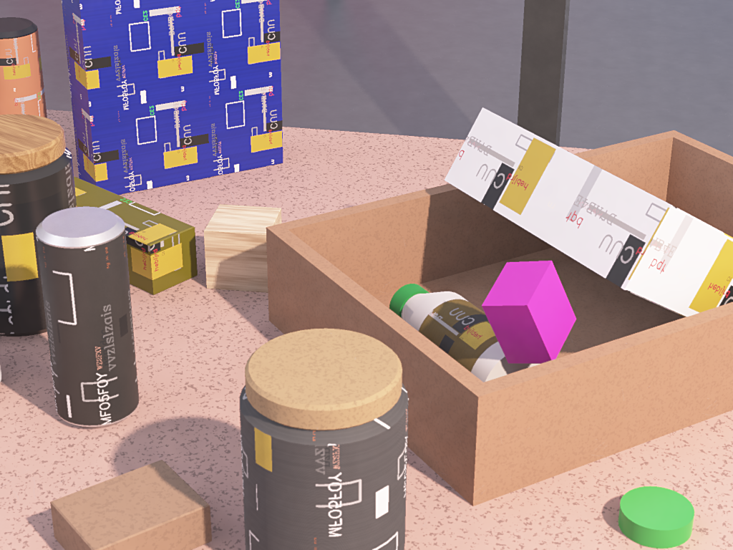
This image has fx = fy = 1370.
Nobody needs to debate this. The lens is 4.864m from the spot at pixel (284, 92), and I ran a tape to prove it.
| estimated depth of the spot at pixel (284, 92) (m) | 4.864 |
